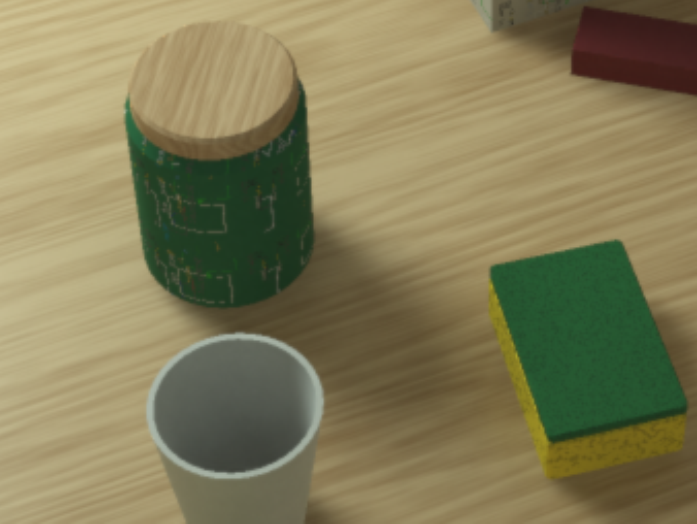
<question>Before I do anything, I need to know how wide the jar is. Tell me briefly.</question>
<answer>Measured across, the jar comes to 84 millimeters.</answer>
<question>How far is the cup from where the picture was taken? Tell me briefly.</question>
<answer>The range from the camera to the cup is 1097 millimeters.</answer>
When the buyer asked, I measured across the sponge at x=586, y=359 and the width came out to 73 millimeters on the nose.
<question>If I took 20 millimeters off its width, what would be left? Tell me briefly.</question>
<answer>That comes to 53 millimeters.</answer>
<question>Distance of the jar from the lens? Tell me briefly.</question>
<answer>The distance between the lens and the jar is 1106 millimeters.</answer>
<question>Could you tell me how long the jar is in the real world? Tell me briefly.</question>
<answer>The overall length of the jar works out to 143 millimeters.</answer>
